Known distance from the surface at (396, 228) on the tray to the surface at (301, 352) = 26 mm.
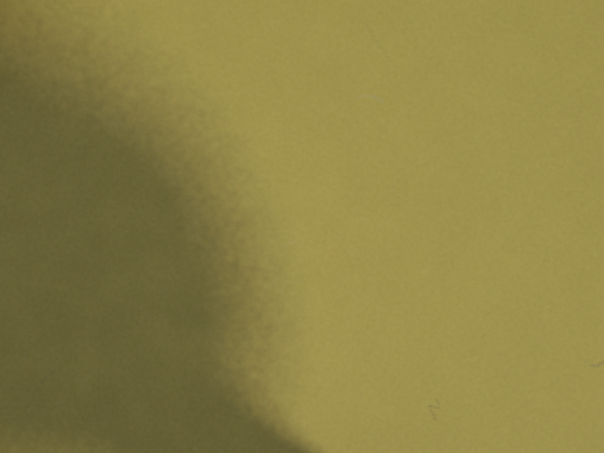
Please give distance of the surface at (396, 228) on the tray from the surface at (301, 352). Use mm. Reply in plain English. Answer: No need to estimate: it's 26 mm.
